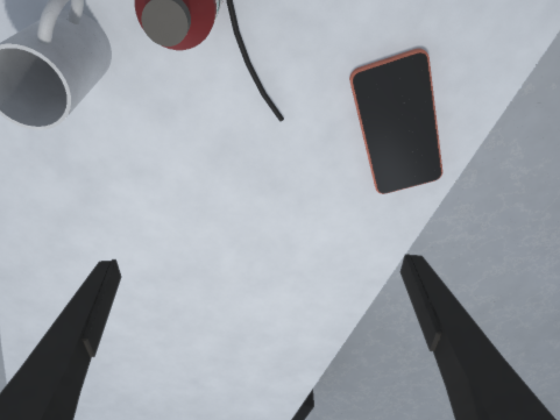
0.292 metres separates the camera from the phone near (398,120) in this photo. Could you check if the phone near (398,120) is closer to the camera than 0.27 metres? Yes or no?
No.

